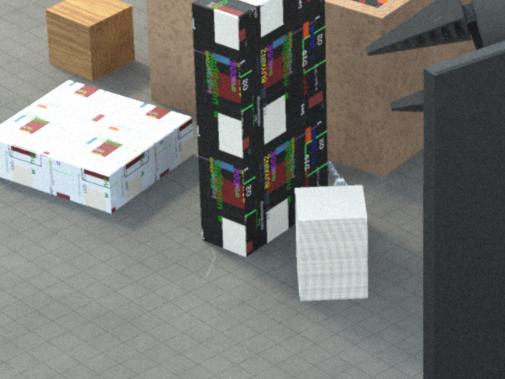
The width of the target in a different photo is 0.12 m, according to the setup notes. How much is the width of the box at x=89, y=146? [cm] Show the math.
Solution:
Distance ~ 189.5 cm
Opposite edges: (6, 121), (169, 170)
Apparent span = sqrt((169 - 6)**2 + (170 - 121)**2) = 170 px
Focal length ~ 2790 px
Real span = distance * apparent span / focal length = 189.5 * 170 / 2790 = 11.5 cm
